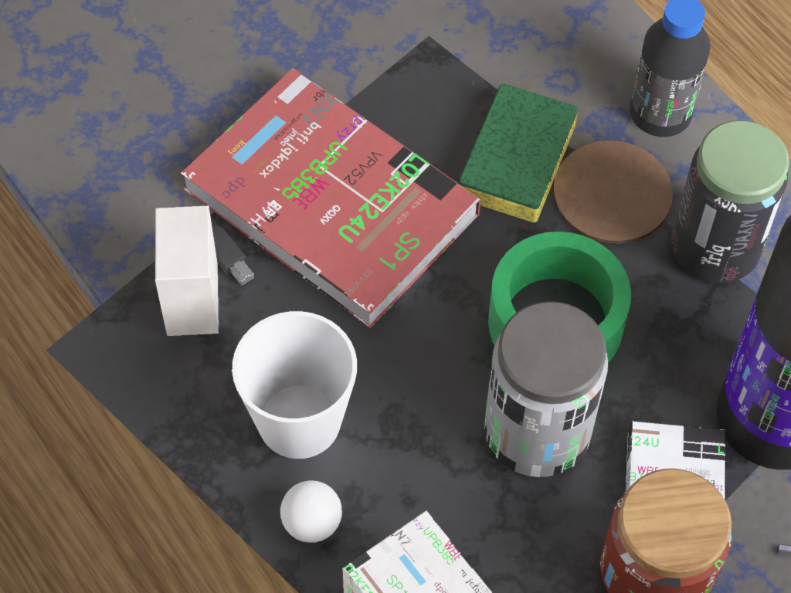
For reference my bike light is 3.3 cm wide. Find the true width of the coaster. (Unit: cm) Width-wise, the coaster comes in at 9 cm.
